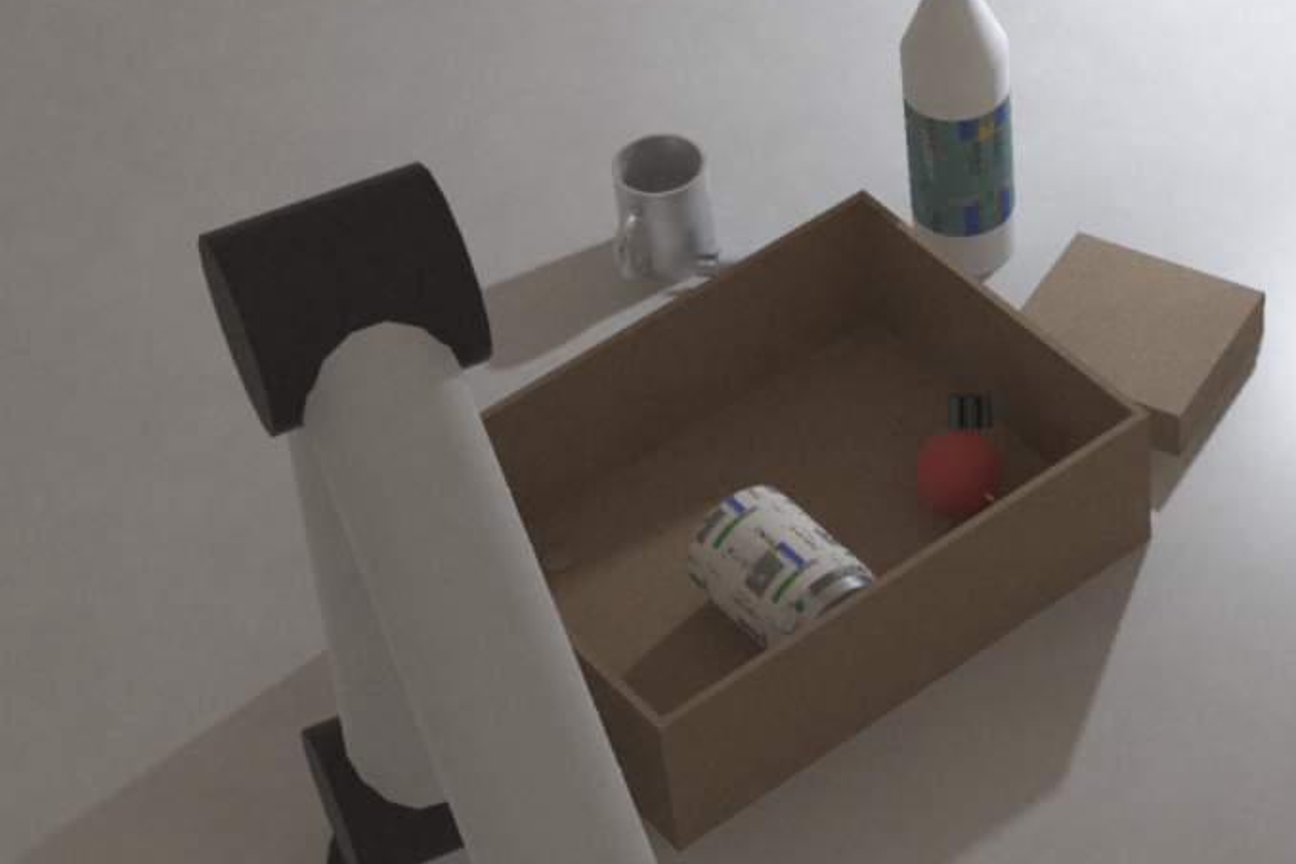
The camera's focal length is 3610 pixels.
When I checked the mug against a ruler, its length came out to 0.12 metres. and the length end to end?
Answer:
The true length of the mug, not its pixel size, is 0.12 metres.
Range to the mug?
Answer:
Relative to the camera, the mug sits at a depth of 2.86 metres.
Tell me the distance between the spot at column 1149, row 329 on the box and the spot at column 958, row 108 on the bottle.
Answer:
Between the spot at column 1149, row 329 on the box and the spot at column 958, row 108 on the bottle, the distance is 0.23 metres.
